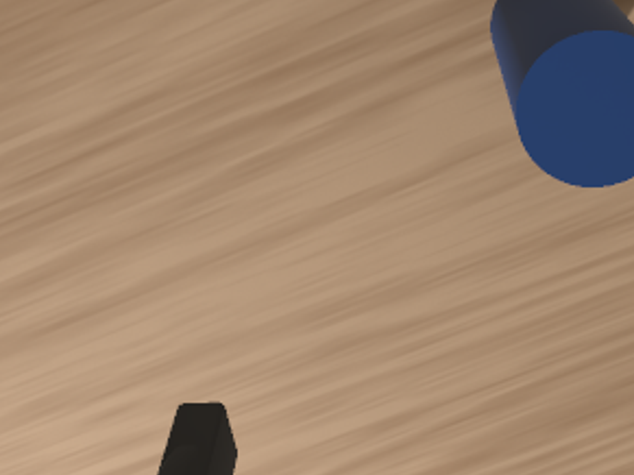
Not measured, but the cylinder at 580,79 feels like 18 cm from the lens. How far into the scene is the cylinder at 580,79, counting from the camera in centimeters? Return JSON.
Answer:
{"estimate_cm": 17.5}
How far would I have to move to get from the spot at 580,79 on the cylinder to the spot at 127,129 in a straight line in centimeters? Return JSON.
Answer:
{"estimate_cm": 12.1}
